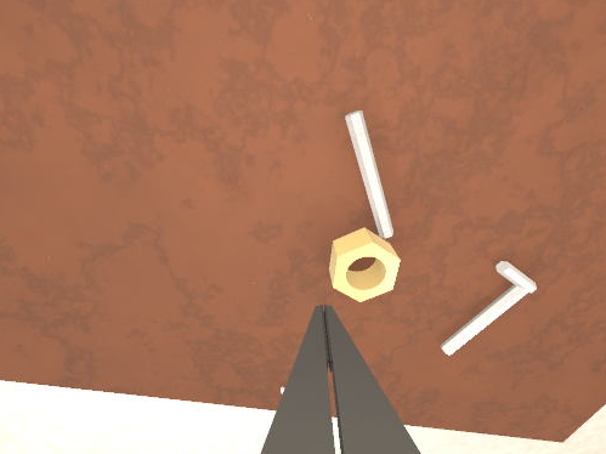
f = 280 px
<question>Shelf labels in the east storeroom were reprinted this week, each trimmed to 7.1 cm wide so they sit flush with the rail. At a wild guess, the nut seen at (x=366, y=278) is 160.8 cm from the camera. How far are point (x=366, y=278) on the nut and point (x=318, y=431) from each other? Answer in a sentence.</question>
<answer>The distance from point (x=366, y=278) on the nut to point (x=318, y=431) is 10.6 cm.</answer>
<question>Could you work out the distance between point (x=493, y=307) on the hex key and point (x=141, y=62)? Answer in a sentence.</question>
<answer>The direct distance between point (x=493, y=307) on the hex key and point (x=141, y=62) works out to 27.1 cm.</answer>
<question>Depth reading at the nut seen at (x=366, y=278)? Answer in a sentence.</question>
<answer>The distance between the lens and the nut seen at (x=366, y=278) is 18.6 cm.</answer>
